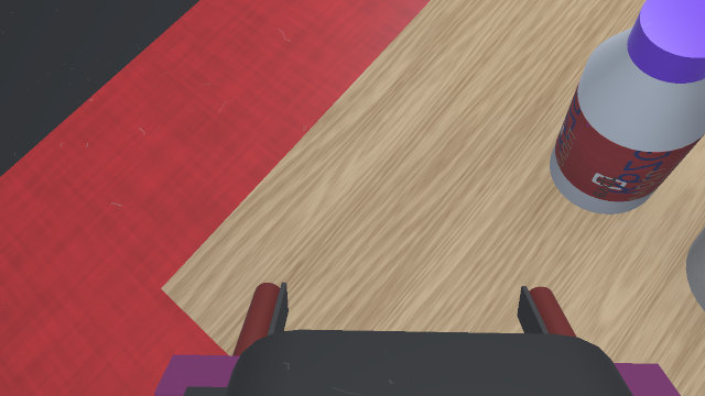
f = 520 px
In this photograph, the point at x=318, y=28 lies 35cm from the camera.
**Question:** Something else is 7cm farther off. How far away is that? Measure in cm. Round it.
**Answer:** 42cm

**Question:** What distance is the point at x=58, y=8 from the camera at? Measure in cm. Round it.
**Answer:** 156cm

